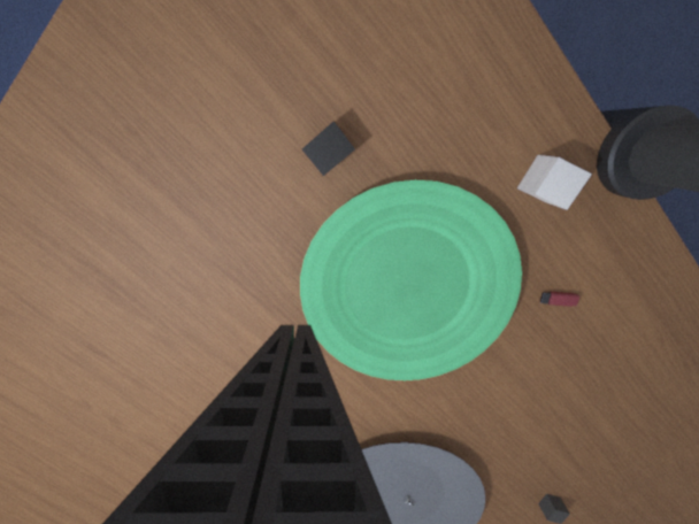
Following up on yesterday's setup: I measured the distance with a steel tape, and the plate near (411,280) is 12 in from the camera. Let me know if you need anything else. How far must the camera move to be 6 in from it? 6 in
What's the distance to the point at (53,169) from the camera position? 11 in
